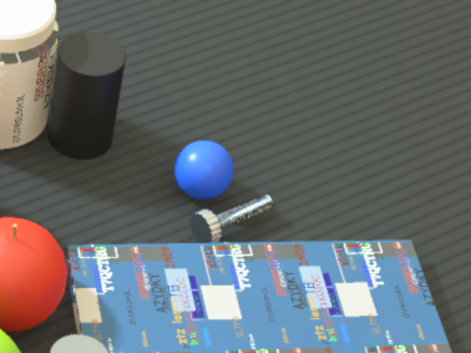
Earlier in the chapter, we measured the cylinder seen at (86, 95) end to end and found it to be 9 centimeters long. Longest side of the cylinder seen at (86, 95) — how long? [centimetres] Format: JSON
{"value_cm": 9}
